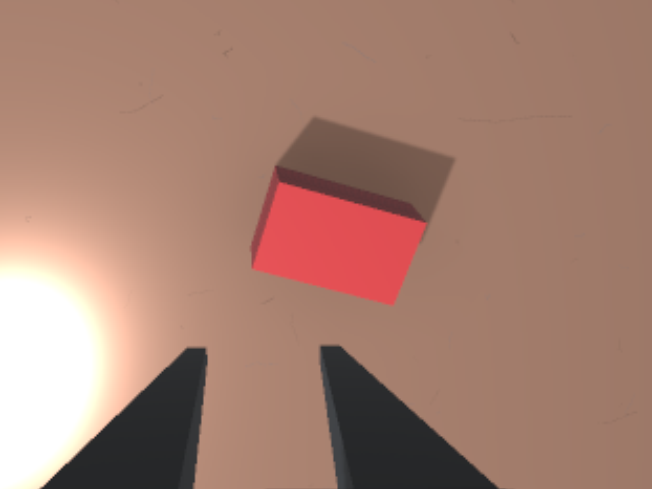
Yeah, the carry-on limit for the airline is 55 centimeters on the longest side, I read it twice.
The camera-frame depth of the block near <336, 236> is 26.8 centimeters.
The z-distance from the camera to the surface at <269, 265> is 26.9 centimeters.
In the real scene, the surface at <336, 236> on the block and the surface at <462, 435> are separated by 13.5 centimeters, point to point.
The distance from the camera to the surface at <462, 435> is 33.9 centimeters.
